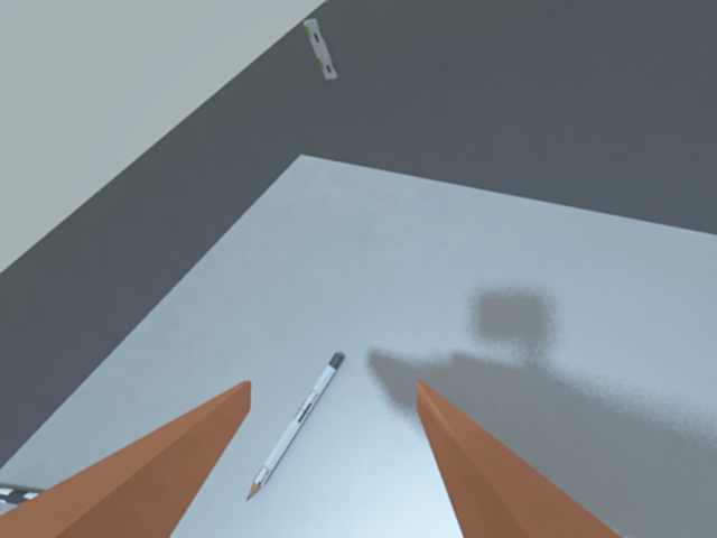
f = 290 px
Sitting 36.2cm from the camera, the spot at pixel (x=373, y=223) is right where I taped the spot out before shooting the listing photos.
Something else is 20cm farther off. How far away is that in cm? 56.2cm
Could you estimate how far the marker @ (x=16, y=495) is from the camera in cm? roughly 30.8cm
